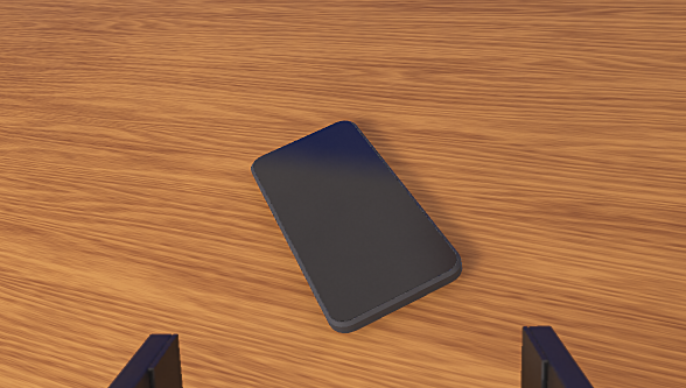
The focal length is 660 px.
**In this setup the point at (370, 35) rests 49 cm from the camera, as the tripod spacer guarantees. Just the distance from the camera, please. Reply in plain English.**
49 cm, going by the figure you gave.

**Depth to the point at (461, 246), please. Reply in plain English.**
The depth is 32.5 cm.

